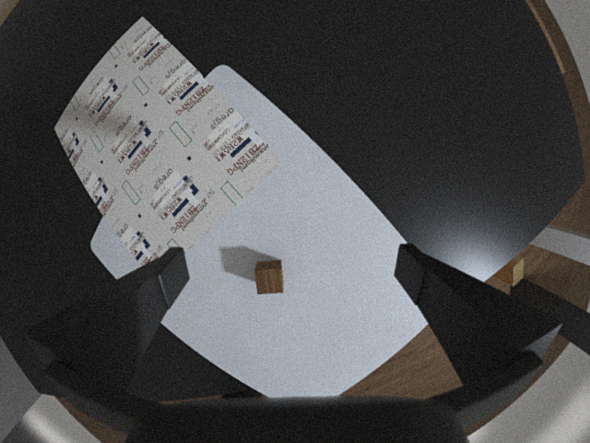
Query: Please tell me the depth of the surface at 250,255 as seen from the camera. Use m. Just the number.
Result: 0.251
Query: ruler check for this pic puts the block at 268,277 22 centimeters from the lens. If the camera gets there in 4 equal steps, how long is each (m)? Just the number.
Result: 0.055
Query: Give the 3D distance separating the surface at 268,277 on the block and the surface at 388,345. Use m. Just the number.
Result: 0.197
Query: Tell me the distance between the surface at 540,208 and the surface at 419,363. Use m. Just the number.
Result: 1.631
